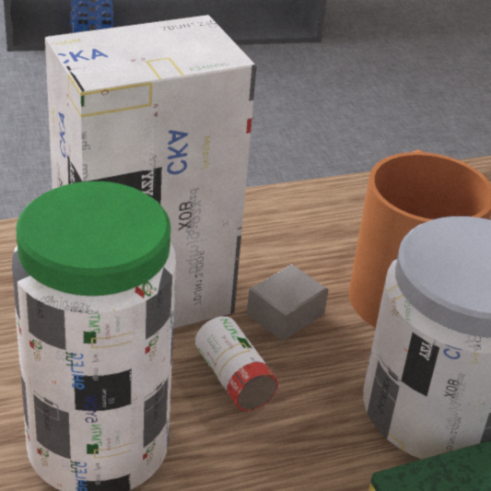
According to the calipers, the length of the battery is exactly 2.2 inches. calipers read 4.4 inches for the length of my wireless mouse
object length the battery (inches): 2.2
